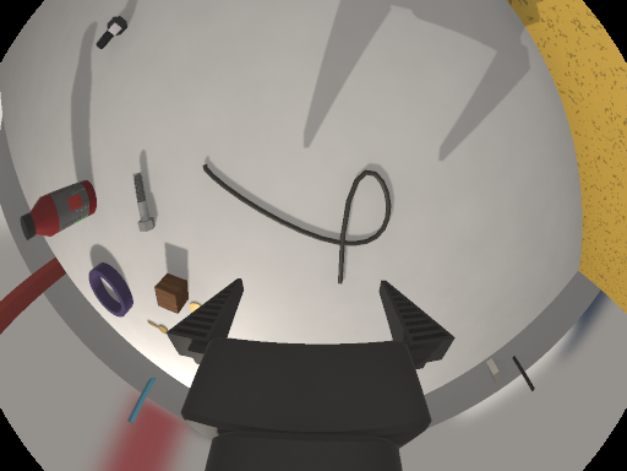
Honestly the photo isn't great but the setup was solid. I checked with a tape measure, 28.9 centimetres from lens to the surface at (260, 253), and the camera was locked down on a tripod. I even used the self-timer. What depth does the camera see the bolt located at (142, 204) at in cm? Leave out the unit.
24.7

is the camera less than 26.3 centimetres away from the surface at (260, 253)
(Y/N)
N

